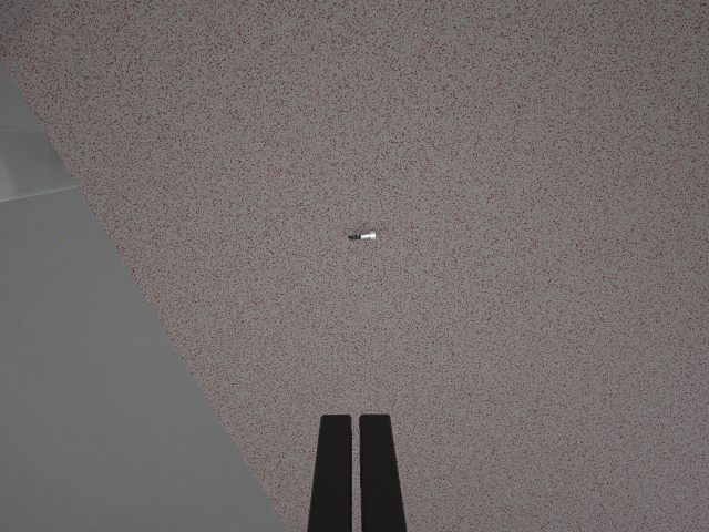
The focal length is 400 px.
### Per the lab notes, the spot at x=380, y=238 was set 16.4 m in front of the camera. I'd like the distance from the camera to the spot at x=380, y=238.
Roughly 16.4 inches. The 16.4 m figure must have the wrong number or unit.

